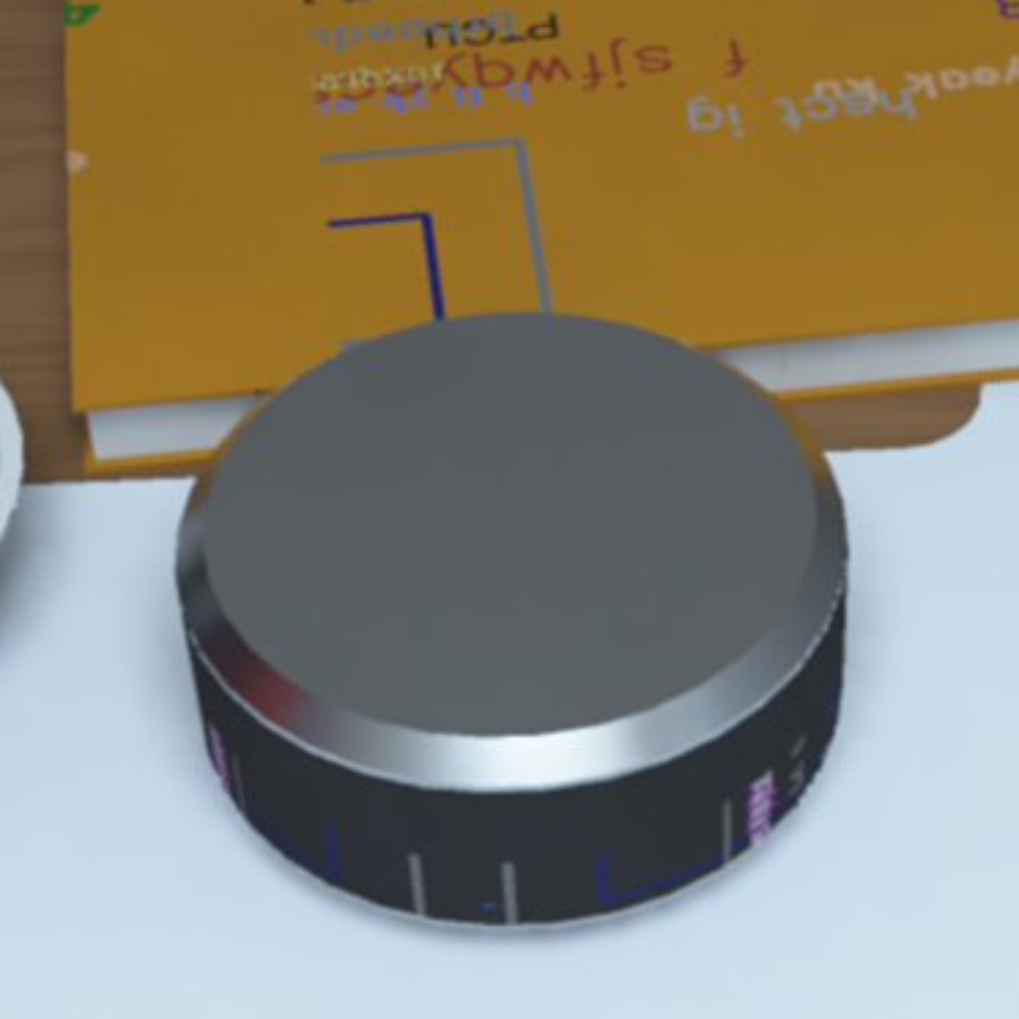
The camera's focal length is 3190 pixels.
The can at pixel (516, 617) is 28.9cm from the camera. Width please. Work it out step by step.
Depth = 28.9 cm (as stated)
Endpoints: (184, 621), (845, 621)
Span in pixels = 845 − 184 = 661 px
Actual span = depth × span in pixels ÷ focal length = 28.9 × 661 ÷ 3190 = 6.0 cm
